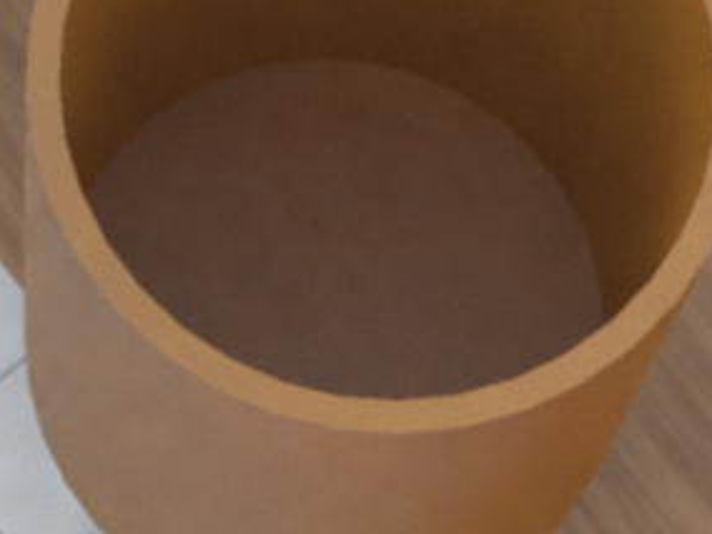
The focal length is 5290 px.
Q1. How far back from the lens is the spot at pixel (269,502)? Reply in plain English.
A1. The spot at pixel (269,502) has a depth from the camera of 0.515 metres.

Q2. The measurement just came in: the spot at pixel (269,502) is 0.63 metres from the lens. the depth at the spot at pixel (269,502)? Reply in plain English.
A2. Along the camera's viewing axis, the spot at pixel (269,502) is 0.63 metres out.

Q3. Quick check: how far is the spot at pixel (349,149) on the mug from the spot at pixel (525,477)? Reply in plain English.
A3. Straight-line distance, the spot at pixel (349,149) on the mug to the spot at pixel (525,477): 0.095 metres.

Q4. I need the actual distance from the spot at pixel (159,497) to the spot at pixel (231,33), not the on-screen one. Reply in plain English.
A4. Between the spot at pixel (159,497) and the spot at pixel (231,33), the distance is 0.072 metres.

